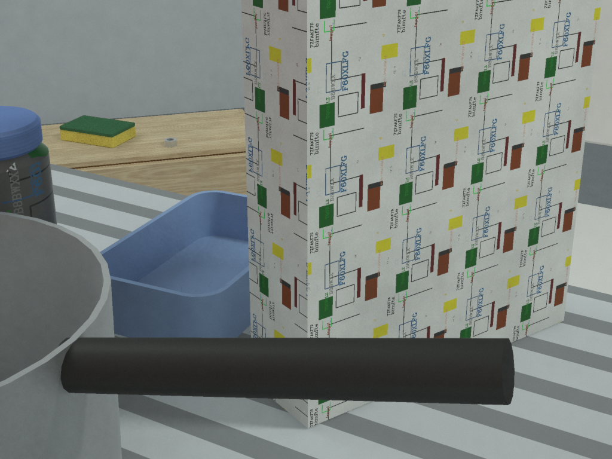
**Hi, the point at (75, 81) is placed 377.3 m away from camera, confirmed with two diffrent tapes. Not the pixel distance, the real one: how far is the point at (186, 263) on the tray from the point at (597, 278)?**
100.9 centimetres or so.

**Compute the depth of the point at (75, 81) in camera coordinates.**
That 377.3 m doesn't fit this picture. I'd estimate 377.3 centimetres.

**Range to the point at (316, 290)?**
49.1 centimetres, roughly.

